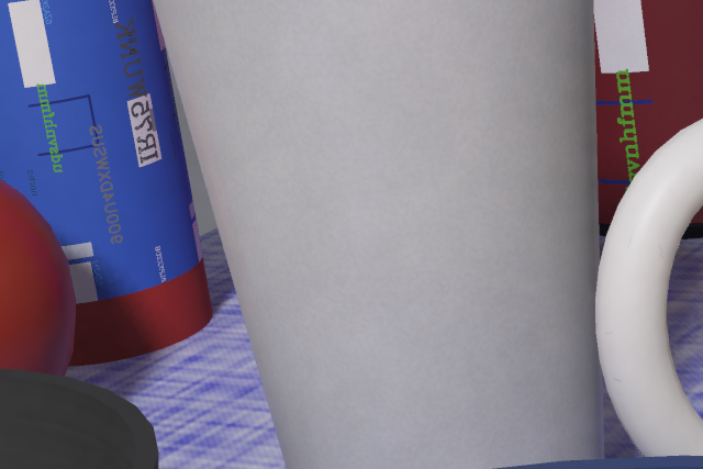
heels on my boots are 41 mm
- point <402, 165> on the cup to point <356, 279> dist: 20 mm
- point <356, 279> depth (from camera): 327 mm
